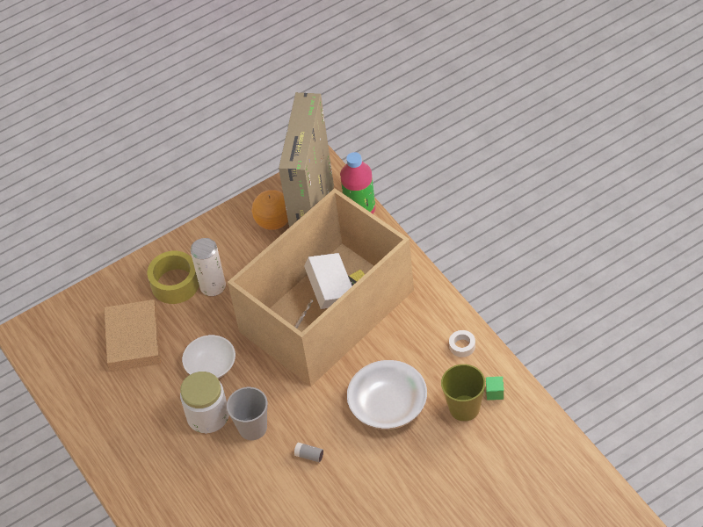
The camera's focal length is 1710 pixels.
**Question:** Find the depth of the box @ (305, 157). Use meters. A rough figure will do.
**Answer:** 3.3 m

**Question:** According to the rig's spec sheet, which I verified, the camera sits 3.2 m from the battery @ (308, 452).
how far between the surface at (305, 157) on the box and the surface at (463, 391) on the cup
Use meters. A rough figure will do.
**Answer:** 0.5 m

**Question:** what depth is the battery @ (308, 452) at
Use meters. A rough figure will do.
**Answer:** 3.2 m

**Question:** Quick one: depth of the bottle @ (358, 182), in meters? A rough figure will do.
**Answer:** 3.5 m

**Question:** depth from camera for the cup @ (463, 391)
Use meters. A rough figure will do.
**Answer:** 3.3 m

